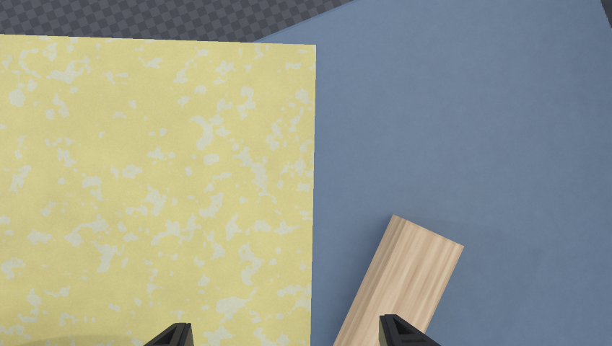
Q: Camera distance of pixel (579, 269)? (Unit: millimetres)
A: Approx. 291 mm.
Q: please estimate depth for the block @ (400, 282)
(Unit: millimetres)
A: Approx. 250 mm.
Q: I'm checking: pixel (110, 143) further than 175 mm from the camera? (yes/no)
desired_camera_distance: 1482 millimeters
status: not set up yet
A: Yes.
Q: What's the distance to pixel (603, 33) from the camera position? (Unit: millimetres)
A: Approx. 290 mm.
